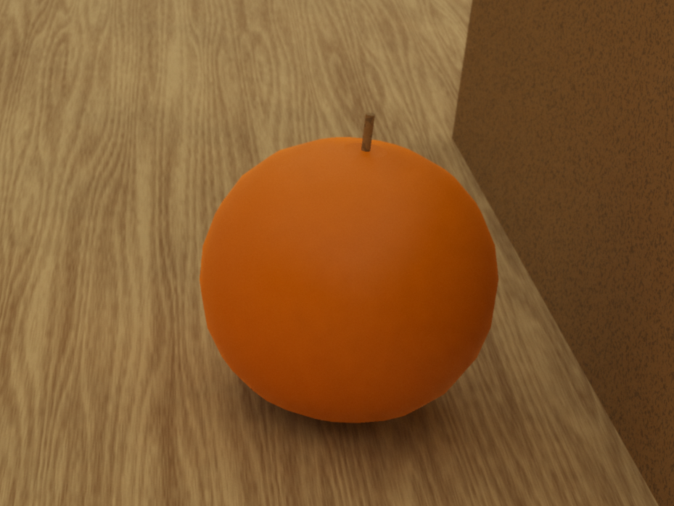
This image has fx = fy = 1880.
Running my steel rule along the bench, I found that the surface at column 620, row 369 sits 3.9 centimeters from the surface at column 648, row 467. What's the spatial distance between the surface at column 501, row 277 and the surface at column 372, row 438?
approximately 13.9 centimeters
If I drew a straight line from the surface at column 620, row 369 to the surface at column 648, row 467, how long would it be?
3.9 centimeters
